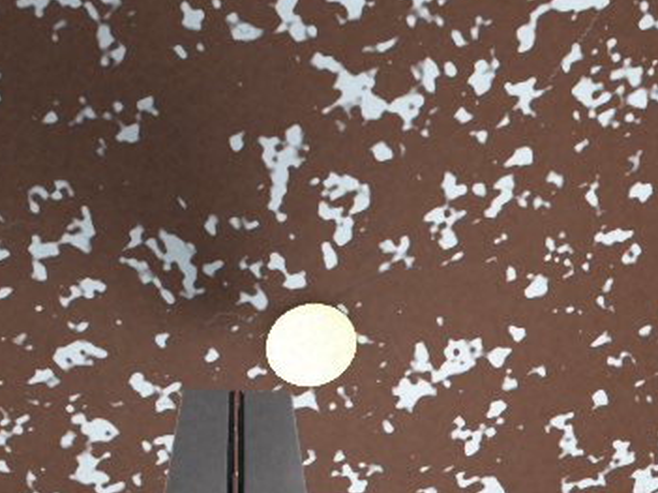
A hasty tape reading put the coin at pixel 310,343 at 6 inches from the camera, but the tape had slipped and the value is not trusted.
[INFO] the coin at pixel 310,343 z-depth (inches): 7
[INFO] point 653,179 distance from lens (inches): 7
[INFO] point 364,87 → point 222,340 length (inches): 3
